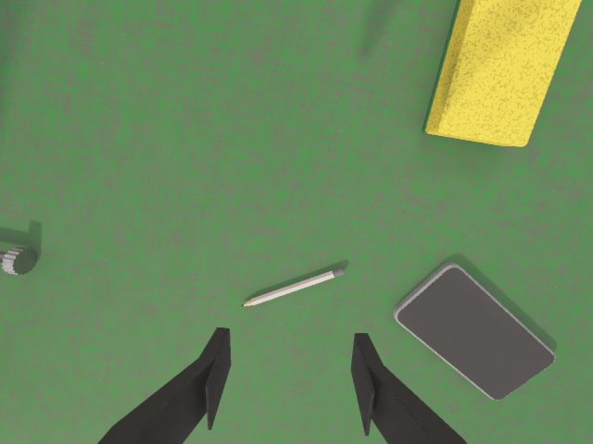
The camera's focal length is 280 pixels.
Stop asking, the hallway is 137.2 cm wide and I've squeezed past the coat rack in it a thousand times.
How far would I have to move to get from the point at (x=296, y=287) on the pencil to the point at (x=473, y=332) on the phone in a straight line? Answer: 17.5 cm
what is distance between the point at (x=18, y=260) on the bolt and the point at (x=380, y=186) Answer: 31.7 cm
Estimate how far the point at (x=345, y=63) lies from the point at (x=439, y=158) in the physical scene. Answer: 10.7 cm
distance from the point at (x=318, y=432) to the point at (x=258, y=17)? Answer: 40.8 cm
